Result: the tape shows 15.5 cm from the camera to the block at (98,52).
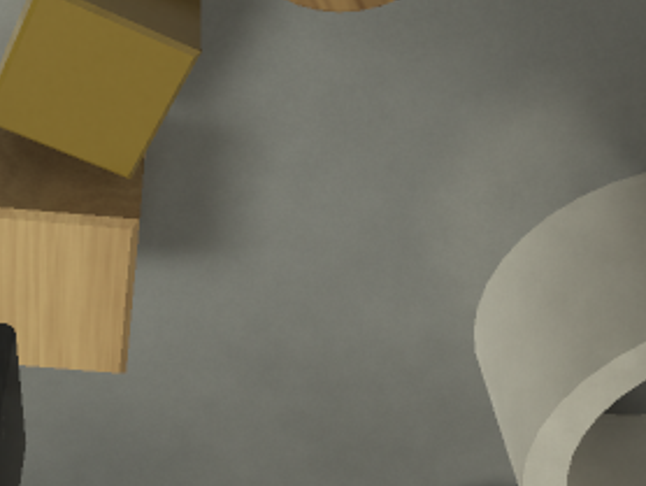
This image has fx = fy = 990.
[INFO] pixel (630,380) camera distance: 19.3 cm
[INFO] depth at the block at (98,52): 15.5 cm
